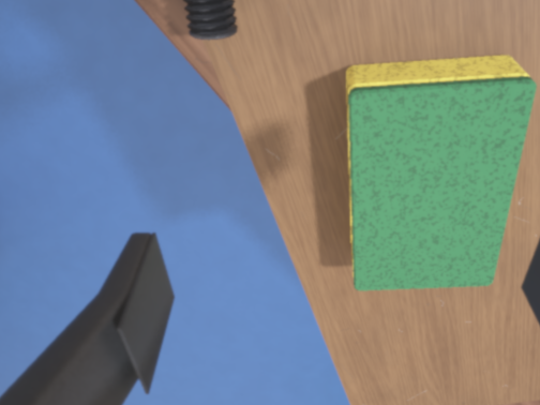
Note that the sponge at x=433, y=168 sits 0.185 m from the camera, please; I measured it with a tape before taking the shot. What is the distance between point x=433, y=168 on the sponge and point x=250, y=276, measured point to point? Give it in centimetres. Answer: 125.2 cm
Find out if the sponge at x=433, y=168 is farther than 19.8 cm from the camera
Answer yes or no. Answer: no
